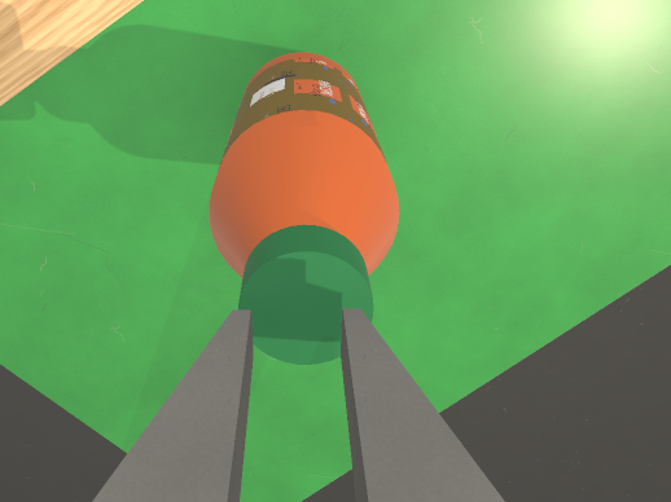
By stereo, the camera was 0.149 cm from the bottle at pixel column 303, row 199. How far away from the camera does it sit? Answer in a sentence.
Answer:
That 0.149 cm doesn't fit this picture. I'd estimate 0.149 m.
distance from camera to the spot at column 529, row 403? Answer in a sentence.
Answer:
The depth is 1.357 m.
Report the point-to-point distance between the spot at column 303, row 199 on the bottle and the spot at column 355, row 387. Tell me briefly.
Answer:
Around 0.057 m, point to point.
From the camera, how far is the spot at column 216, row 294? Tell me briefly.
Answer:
0.319 m from the camera.
